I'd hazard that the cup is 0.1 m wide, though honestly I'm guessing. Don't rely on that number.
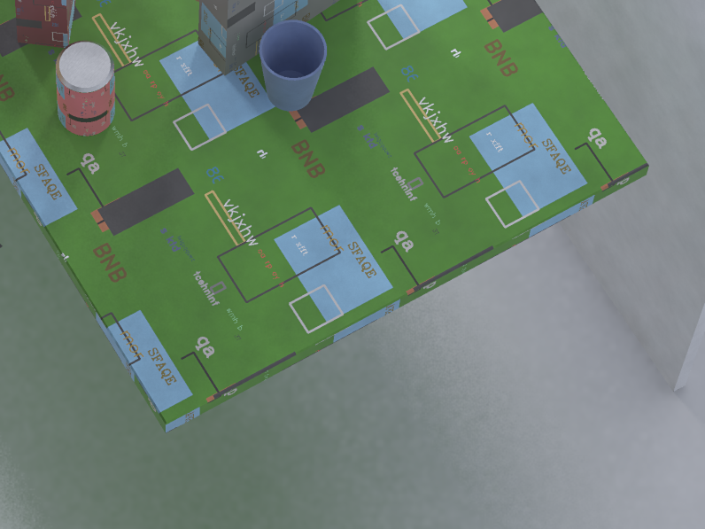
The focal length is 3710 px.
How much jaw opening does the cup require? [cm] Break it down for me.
Distance from the camera ≈ 427.3 cm
Edges: (261, 65), (322, 65)
Apparent size = 322 - 261 = 61 px
True size = distance from the camera · apparent size / focal length = 427.3 · 61 / 3710 = 7.0 cm
